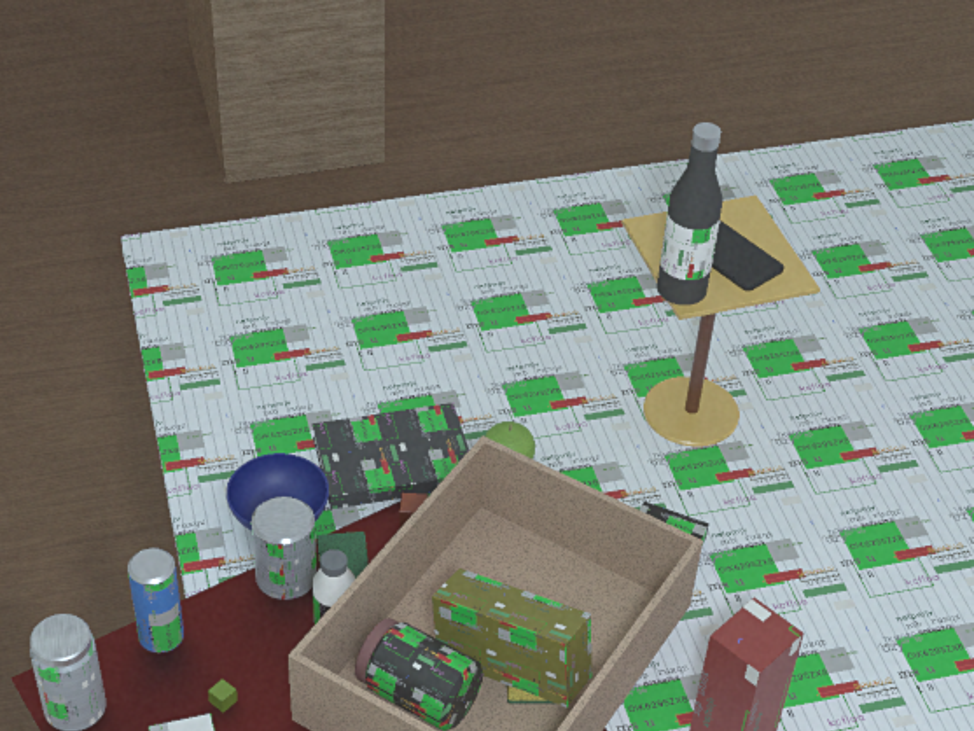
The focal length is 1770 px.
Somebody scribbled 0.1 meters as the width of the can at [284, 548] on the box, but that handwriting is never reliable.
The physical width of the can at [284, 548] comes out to 0.07 meters.
